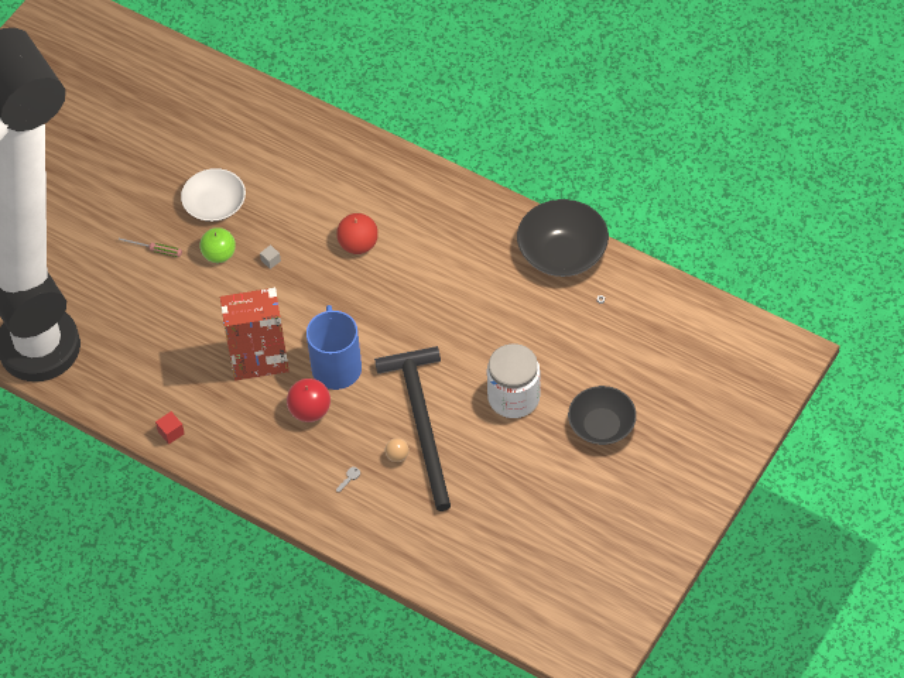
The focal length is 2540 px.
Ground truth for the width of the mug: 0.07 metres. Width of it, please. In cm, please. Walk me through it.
True span ≈ 7.0 cm (your figure)
So the width is 7.0 cm.
